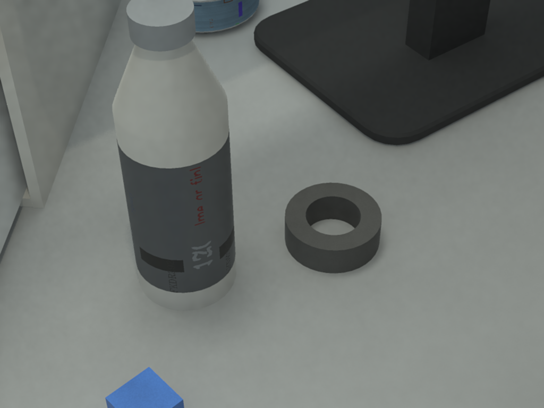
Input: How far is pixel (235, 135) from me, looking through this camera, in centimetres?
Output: 63.6 centimetres
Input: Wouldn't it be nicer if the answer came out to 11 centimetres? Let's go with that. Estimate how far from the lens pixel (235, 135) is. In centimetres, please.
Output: 63.6 centimetres
